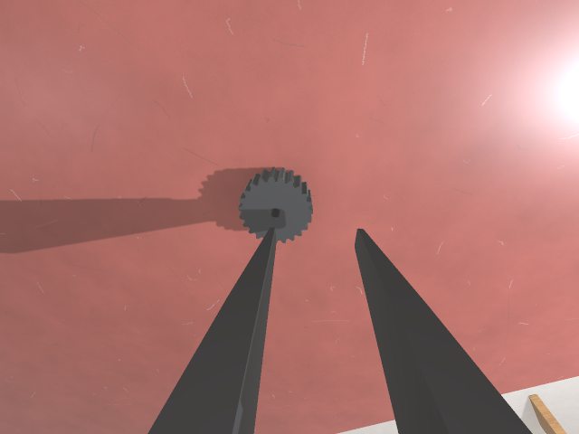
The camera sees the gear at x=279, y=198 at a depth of 17.3 cm.
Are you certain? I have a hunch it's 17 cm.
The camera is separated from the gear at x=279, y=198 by 17.3 cm.
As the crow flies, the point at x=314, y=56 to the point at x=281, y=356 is 31.4 cm.
